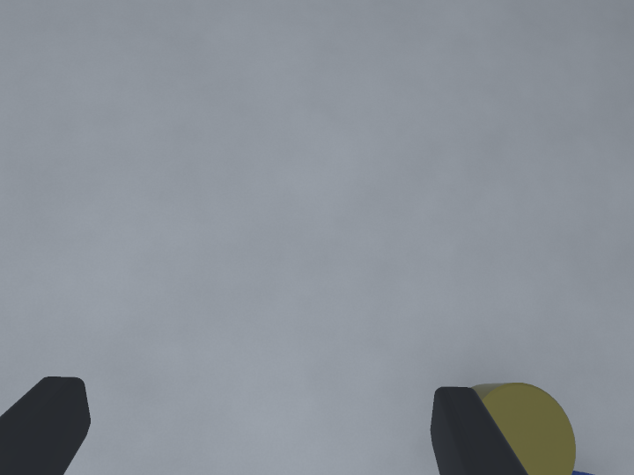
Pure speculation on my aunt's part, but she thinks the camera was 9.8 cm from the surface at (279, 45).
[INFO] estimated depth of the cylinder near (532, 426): 21 cm
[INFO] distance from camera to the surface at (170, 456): 20.8 cm
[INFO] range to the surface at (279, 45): 27.6 cm
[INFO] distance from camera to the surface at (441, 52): 29.5 cm
